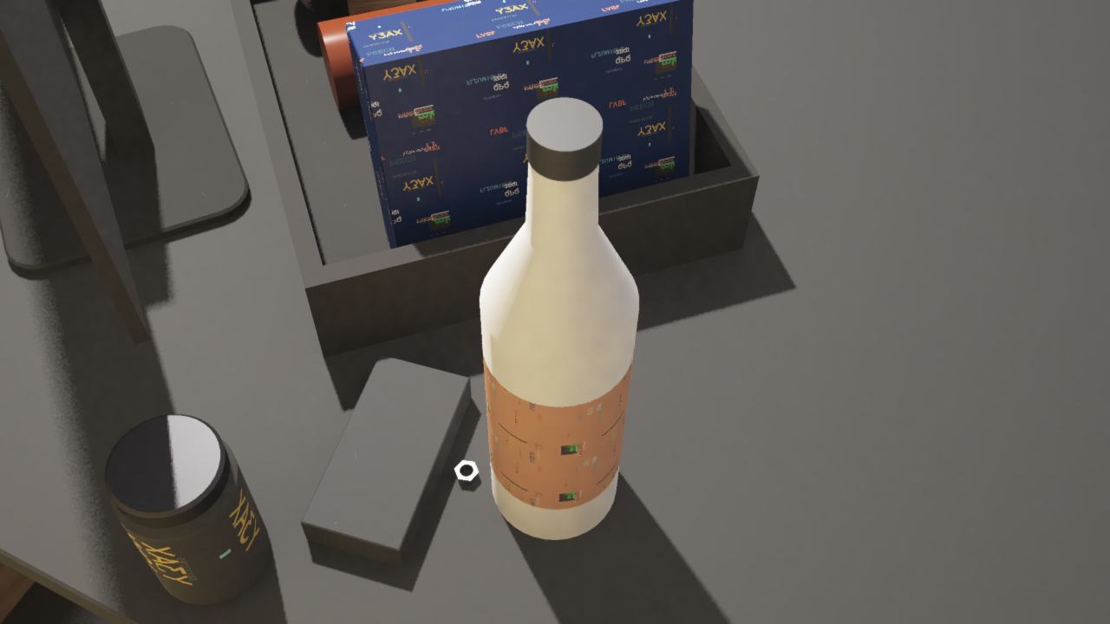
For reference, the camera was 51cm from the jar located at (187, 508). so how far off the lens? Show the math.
Distance = 51.0 cm (your figure)
No estimate is needed, so the answer is 51.0 cm.
